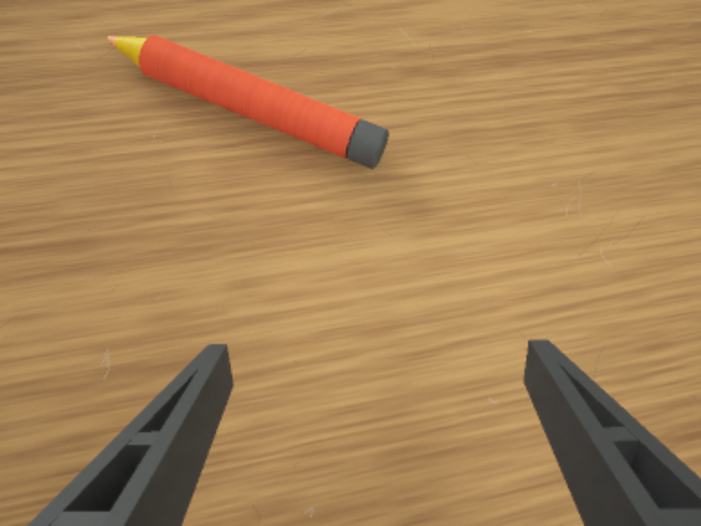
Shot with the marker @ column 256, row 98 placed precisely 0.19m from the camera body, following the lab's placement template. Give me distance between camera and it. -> 0.19m
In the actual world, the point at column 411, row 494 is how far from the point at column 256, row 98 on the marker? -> 0.155m
